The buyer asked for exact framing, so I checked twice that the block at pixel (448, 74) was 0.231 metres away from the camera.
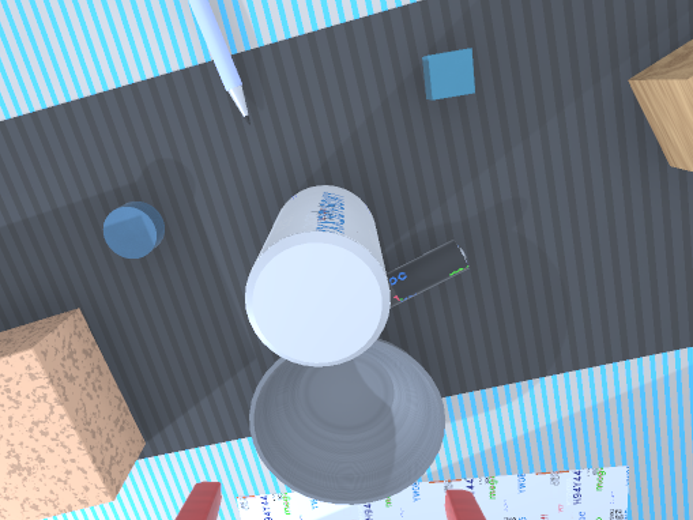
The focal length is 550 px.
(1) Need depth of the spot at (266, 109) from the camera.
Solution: Roughly 0.252 metres
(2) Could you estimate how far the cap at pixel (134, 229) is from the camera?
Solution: Roughly 0.255 metres
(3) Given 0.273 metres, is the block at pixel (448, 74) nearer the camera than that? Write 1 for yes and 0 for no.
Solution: 1
